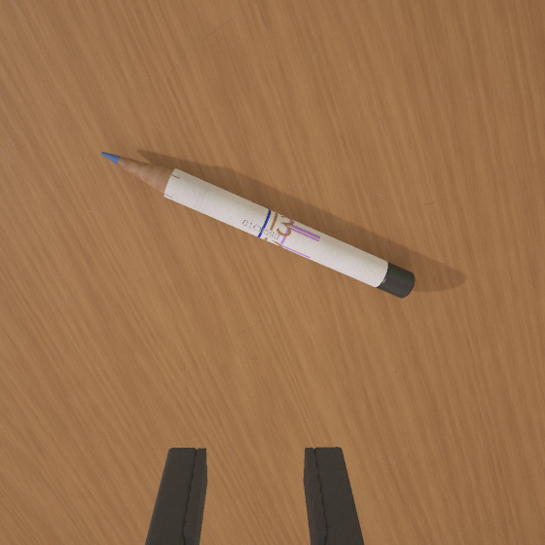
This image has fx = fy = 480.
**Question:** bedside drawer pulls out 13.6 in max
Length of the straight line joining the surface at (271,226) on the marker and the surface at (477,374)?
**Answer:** 4.9 in

